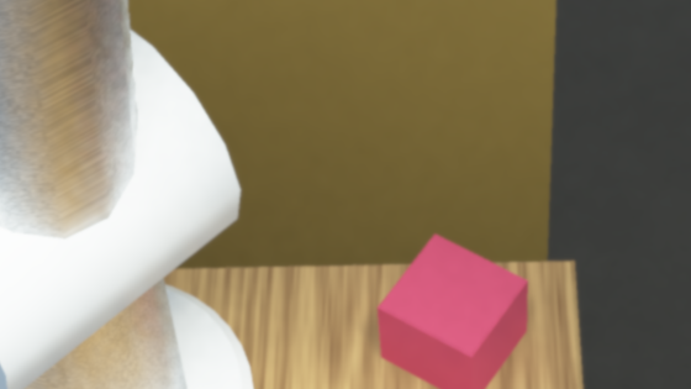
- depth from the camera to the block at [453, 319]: 763 mm.
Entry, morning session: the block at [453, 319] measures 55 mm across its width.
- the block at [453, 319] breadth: 55 mm.
